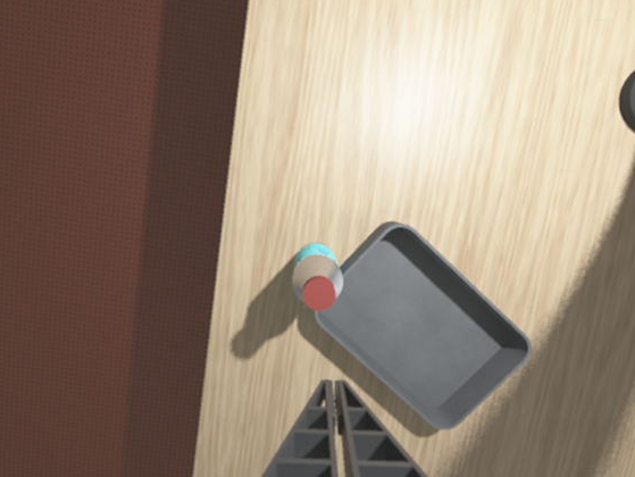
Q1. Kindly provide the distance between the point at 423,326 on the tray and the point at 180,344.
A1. 1132mm

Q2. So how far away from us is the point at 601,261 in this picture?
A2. 497mm

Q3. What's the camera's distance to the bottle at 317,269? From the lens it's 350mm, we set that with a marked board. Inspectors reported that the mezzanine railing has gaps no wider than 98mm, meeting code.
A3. 350mm

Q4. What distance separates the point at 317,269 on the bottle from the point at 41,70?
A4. 1457mm

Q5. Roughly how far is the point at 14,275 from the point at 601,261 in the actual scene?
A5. 1748mm

